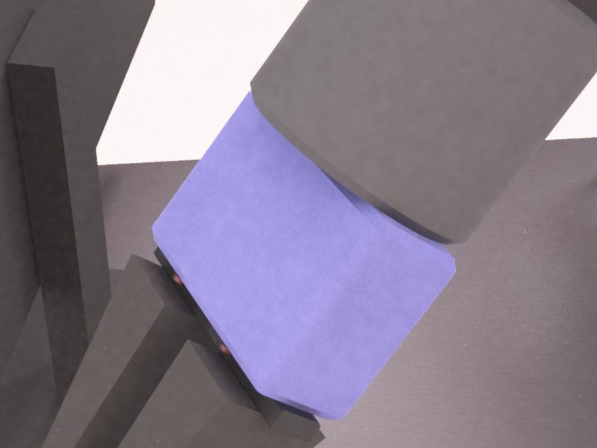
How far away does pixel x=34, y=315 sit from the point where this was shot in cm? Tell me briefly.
Pixel x=34, y=315 has a depth from the camera of 97.7 cm.
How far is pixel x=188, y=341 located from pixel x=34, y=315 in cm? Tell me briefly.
The distance from pixel x=188, y=341 to pixel x=34, y=315 is 62.1 cm.
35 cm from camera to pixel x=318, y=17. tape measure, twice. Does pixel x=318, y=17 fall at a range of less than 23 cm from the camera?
No
